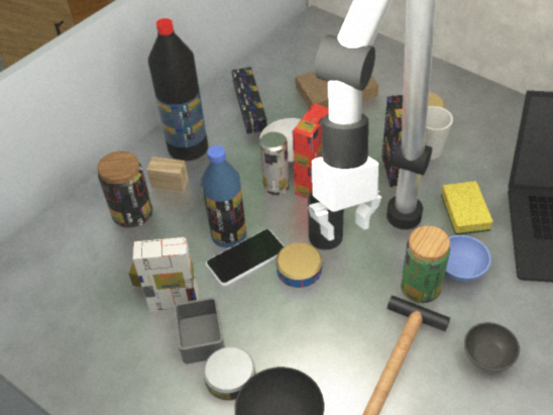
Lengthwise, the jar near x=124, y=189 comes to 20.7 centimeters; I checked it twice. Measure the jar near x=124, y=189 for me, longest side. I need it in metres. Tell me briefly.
It's 0.207 m long.

